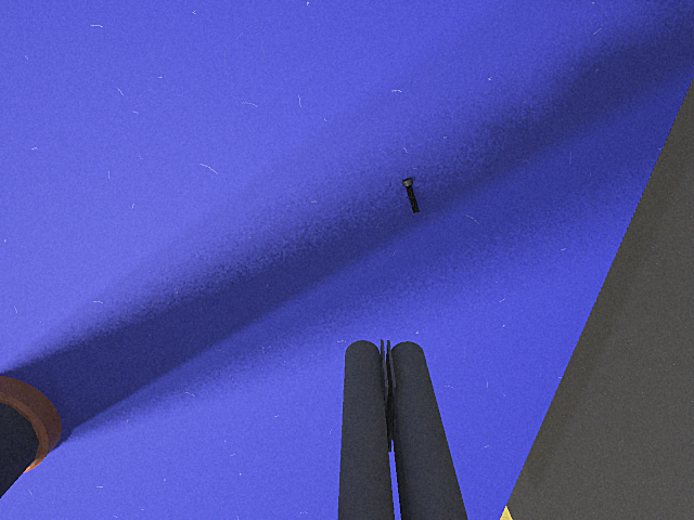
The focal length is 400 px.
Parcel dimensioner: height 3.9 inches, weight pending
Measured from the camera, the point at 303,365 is 13.2 inches away.
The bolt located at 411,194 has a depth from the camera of 11.1 inches.
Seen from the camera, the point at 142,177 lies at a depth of 11.1 inches.
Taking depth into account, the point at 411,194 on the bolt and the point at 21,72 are 10.5 inches apart.
